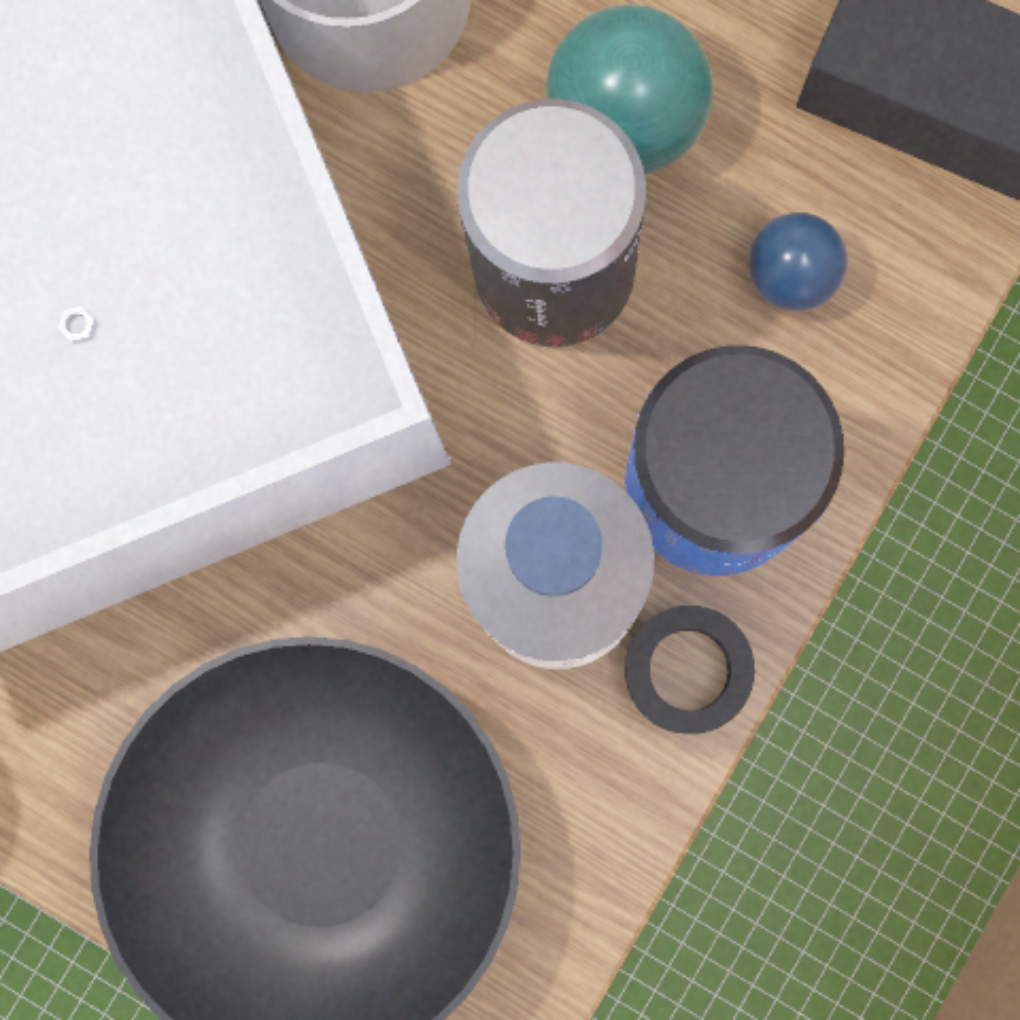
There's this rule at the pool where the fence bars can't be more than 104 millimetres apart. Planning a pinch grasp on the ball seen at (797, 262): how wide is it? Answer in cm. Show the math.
Depth ≈ 74.7 cm
Edges: (749, 262), (846, 262)
Size in pixels = 846 − 749 = 97 px
Focal length ≈ 1890 px
Physical size = depth × size in pixels / focal length = 74.7 × 97 / 1890 = 3.8 cm
